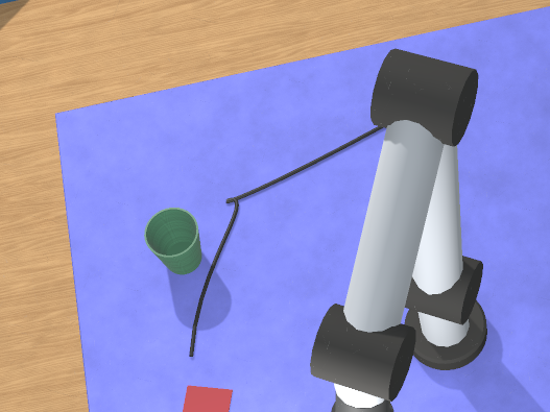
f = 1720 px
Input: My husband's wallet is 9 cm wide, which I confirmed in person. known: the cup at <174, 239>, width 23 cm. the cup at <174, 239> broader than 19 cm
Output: yes
